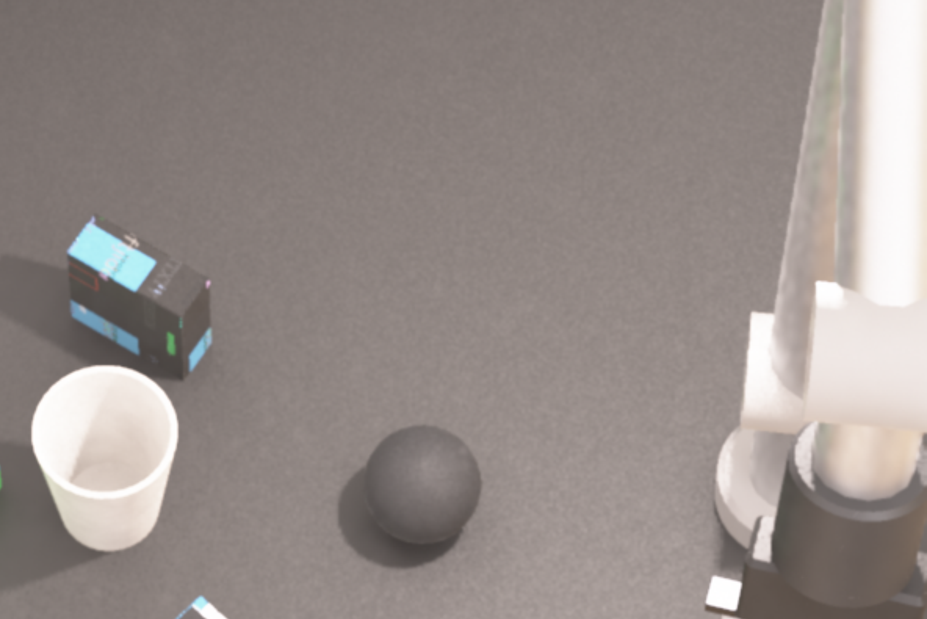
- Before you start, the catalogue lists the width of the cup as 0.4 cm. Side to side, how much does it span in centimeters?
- It looks closer to 8 cm, so I'd double-check that 0.4 cm.
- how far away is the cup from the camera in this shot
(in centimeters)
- 345 cm
